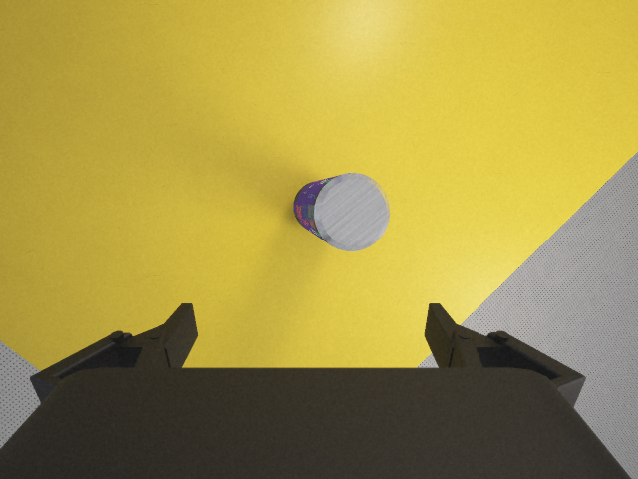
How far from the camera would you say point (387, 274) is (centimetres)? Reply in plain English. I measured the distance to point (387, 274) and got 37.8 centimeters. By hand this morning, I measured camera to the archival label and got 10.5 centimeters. It's 37.8 centimeters away.
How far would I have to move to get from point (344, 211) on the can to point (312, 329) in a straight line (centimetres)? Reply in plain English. 19.4 centimeters
